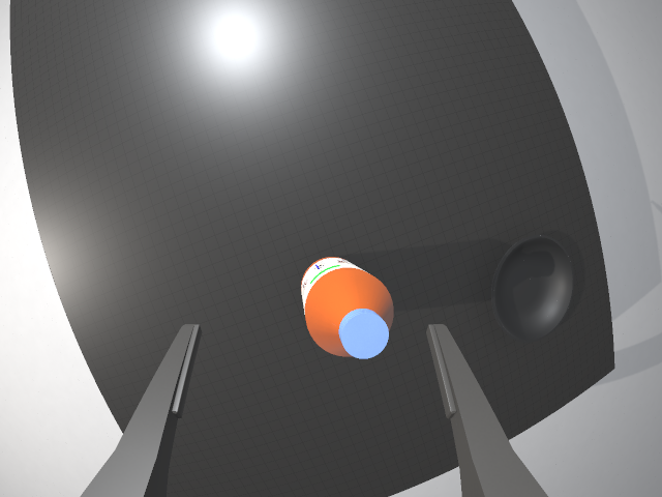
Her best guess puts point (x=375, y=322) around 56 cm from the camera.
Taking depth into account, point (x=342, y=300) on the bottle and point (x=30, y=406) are 180 cm apart.
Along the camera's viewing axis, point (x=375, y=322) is 22 cm out.
